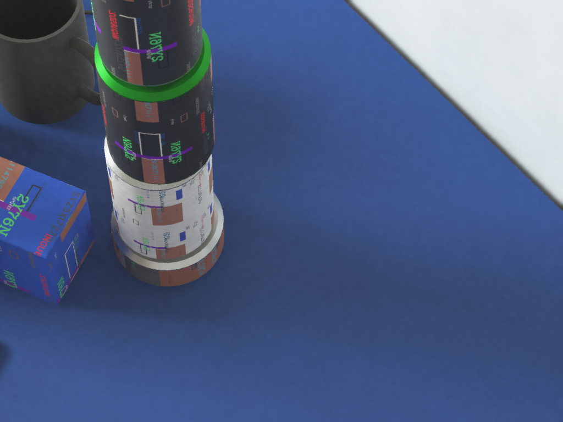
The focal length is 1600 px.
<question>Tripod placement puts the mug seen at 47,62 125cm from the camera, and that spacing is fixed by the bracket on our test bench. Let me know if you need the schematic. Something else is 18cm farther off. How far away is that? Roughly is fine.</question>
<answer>It works out to 143cm.</answer>
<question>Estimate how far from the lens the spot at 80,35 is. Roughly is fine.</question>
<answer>It's 126cm away.</answer>
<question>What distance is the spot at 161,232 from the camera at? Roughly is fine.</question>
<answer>Depth: 118cm.</answer>
